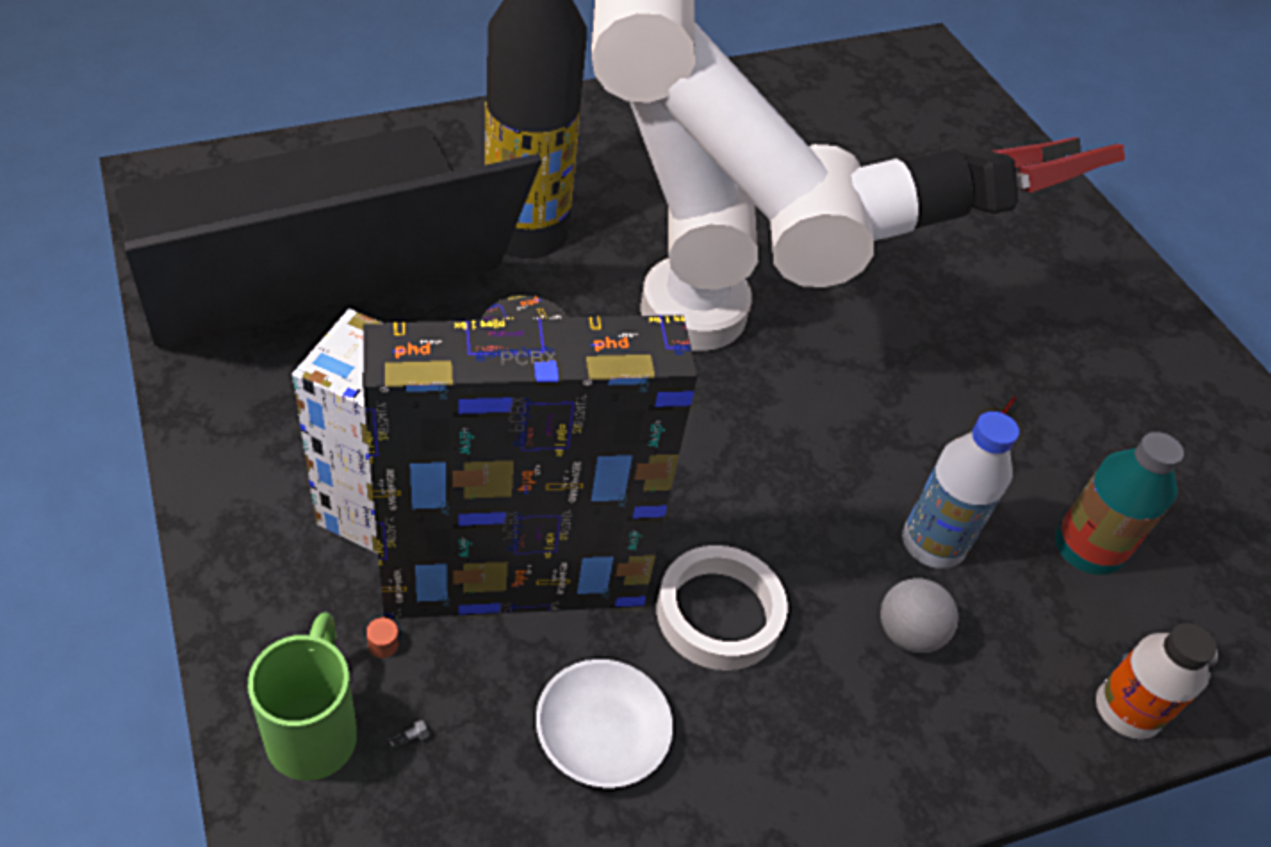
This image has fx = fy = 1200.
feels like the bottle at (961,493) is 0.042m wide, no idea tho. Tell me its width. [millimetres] 52 millimeters
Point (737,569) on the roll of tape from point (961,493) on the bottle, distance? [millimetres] 182 millimeters
